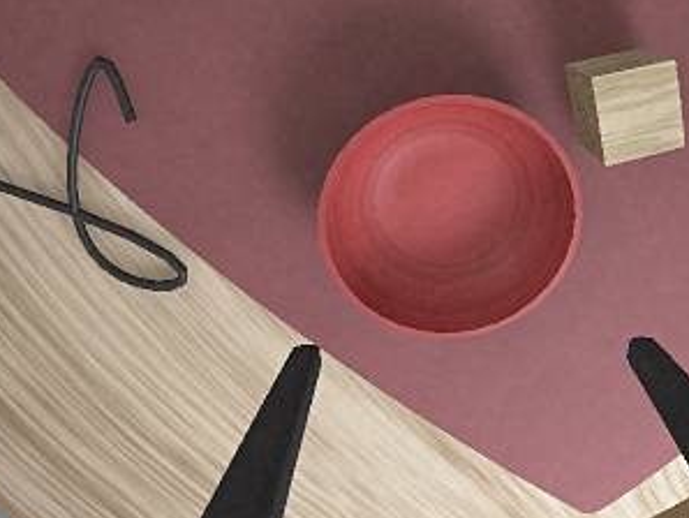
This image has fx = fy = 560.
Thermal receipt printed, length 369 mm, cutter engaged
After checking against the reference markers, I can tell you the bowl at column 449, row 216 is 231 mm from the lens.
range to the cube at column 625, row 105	173 mm
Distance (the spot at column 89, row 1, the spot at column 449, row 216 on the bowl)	183 mm
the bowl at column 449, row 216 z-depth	231 mm
